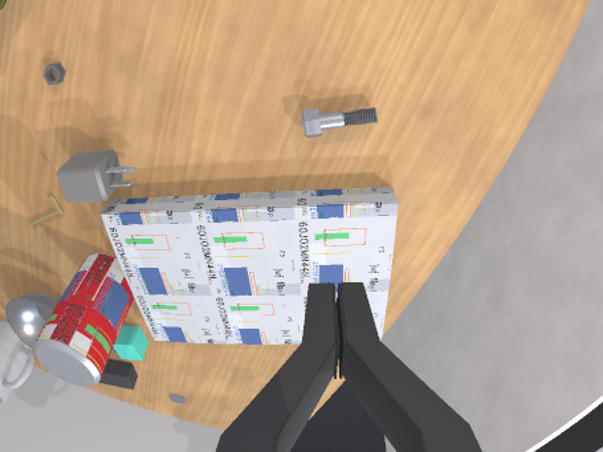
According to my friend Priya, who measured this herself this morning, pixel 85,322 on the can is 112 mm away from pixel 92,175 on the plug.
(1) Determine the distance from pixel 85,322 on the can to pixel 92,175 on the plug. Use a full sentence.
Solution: The direct distance between pixel 85,322 on the can and pixel 92,175 on the plug works out to 112 mm.
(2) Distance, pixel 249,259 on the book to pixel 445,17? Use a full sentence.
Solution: A straight line from pixel 249,259 on the book to pixel 445,17 would be 219 mm long.
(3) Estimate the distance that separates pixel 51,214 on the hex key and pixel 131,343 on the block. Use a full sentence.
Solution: The segment joining pixel 51,214 on the hex key and pixel 131,343 on the block has a length of 153 mm.
